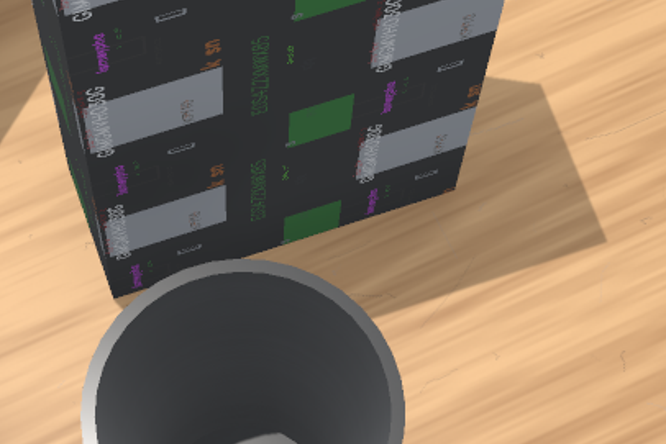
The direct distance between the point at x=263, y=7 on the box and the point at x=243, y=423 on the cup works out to 145 mm.
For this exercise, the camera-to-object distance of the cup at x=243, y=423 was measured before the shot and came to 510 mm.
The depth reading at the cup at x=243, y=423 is 510 mm.
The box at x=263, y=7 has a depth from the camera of 400 mm.
